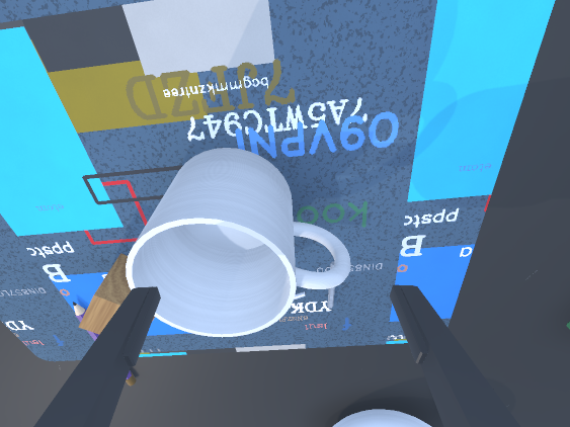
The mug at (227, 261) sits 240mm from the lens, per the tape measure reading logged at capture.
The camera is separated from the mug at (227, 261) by 240mm.
